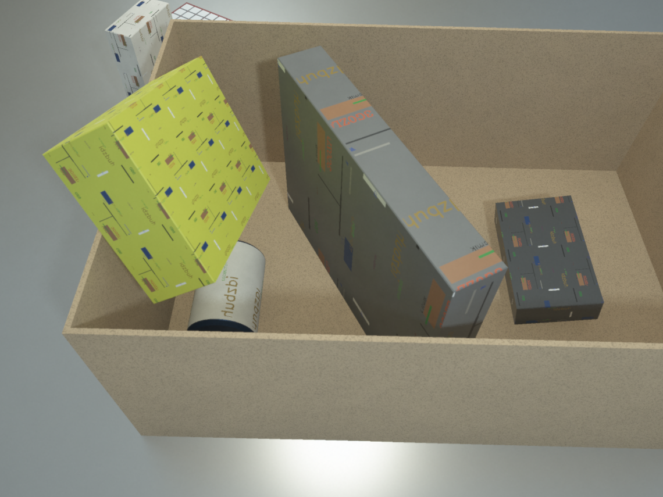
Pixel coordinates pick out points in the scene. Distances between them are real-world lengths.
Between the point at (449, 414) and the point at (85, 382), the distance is 0.386m.
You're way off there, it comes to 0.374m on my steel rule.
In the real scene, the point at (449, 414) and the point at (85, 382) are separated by 0.374m, point to point.
